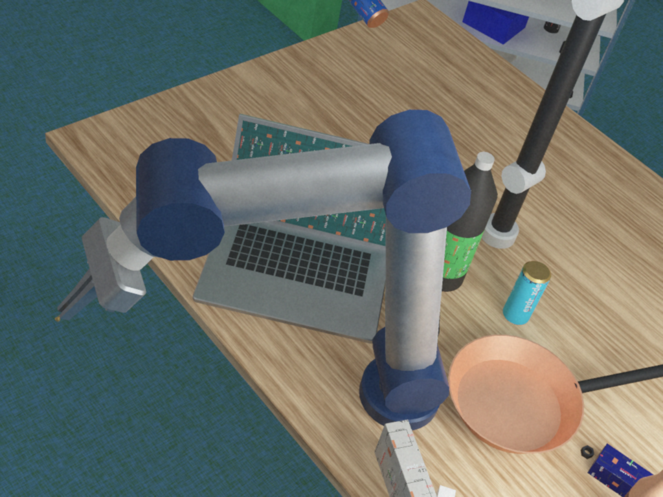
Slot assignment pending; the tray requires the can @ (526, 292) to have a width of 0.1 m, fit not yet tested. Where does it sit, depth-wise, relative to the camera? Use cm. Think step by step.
Actual span ≈ 5.1 cm
Edge pixels: (513, 286), (539, 299)
Apparent span = √((539 - 513)² + (299 - 286)²) = 29 px
Focal length ≈ 890 px
Distance = focal length · actual span / apparent span = 890 · 5.1 / 29 = 156.5 cm
